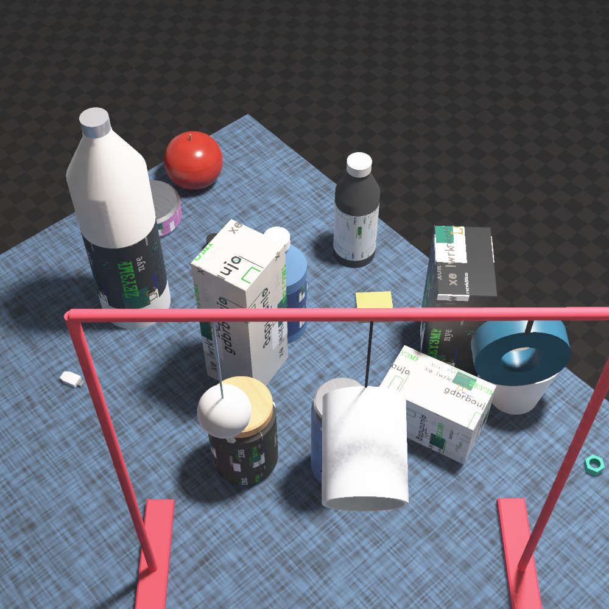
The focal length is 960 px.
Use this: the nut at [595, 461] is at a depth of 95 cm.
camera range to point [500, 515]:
90.9 cm
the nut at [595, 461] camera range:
95 cm
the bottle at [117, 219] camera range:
91.8 cm
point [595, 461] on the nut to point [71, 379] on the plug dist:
54.4 cm
